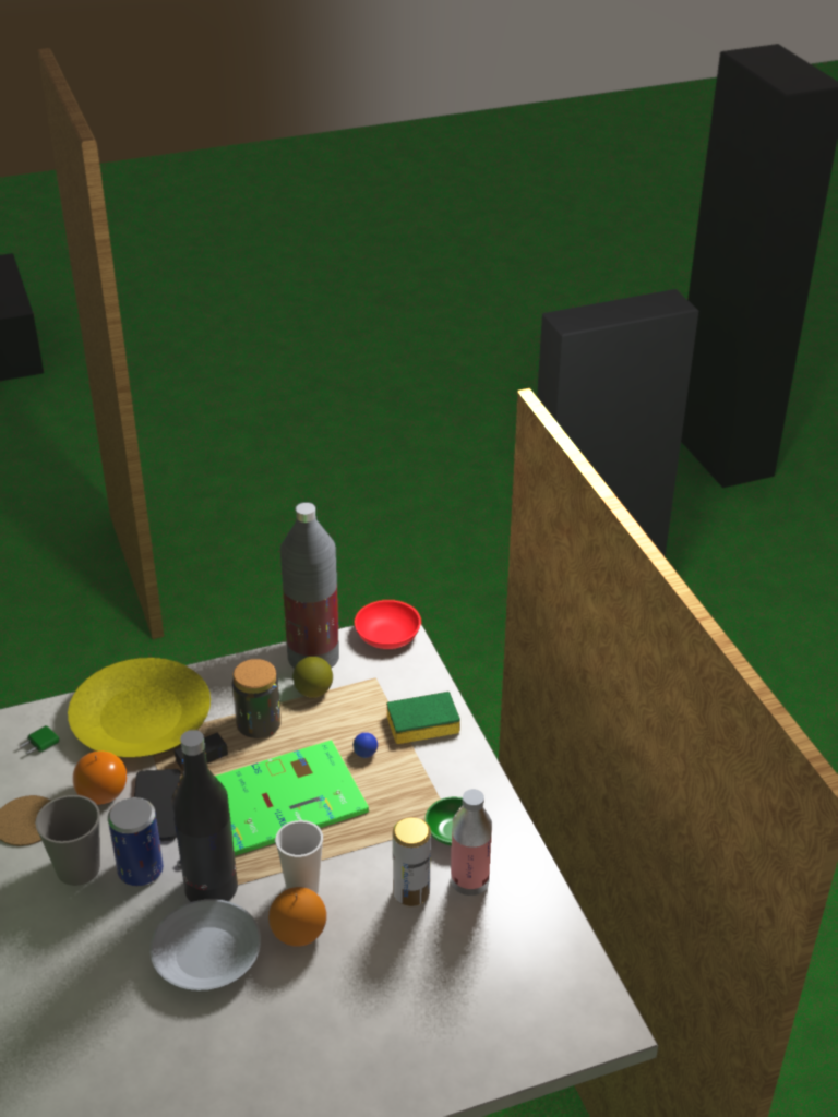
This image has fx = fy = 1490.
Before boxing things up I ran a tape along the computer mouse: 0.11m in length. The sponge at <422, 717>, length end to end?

around 0.11m

